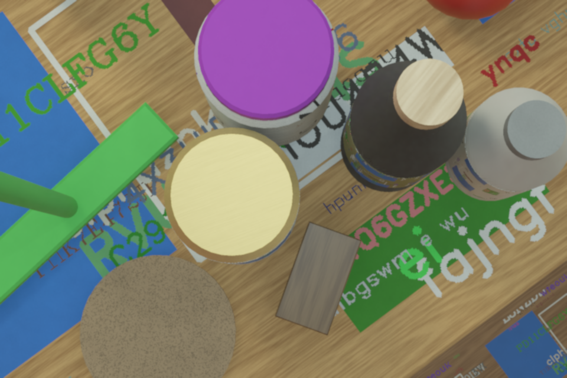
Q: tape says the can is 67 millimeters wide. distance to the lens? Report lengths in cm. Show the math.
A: Real size ~ 6.7 cm (as stated)
Edges: (166, 178), (298, 211)
Size in pixels = sqrt((298 - 166)**2 + (211 - 178)**2) = 136 px
Focal length ~ 1260 px
Depth = focal length * real size / size in pixels = 1260 * 6.7 / 136 = 62.1 cm
